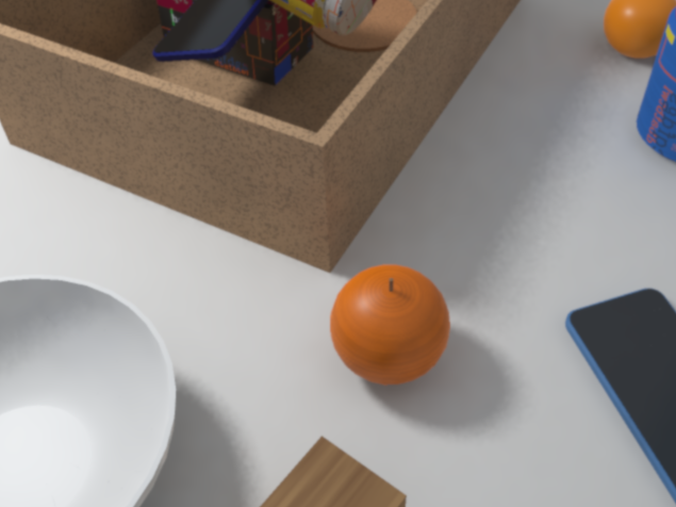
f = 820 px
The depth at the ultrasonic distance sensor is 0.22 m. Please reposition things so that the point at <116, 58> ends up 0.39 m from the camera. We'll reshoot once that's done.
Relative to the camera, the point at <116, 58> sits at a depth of 0.74 m.
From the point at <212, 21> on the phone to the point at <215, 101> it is 0.14 m.
